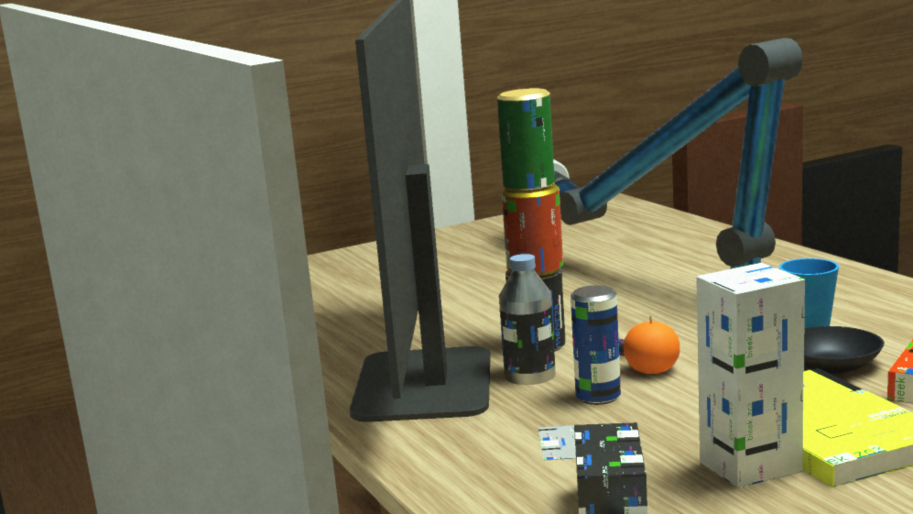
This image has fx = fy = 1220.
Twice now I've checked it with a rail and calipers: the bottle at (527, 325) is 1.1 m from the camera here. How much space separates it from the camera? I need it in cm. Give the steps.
Distance = 110.0 cm (given)
No estimate is needed, so the answer is 110.0 cm.
